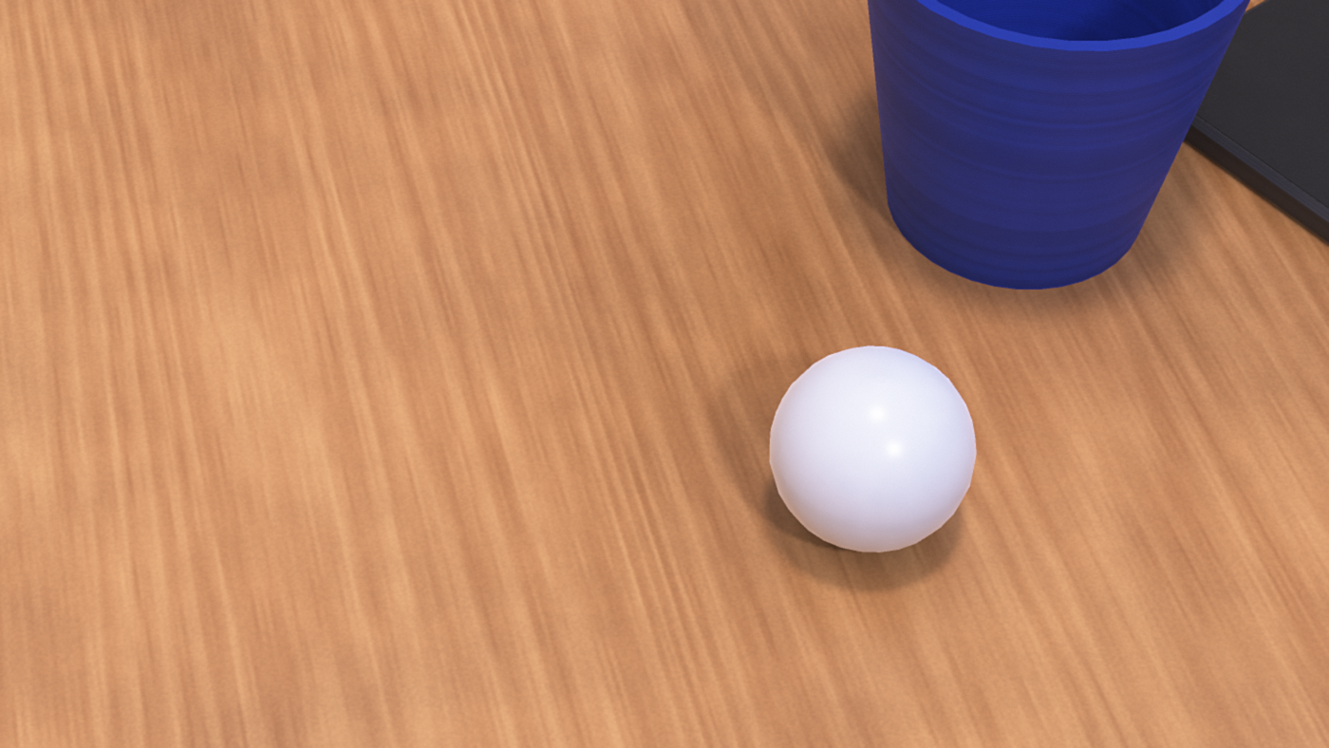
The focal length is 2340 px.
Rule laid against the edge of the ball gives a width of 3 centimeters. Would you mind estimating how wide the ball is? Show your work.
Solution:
True size ≈ 3.0 cm (as stated)
So the width is 3.0 cm.
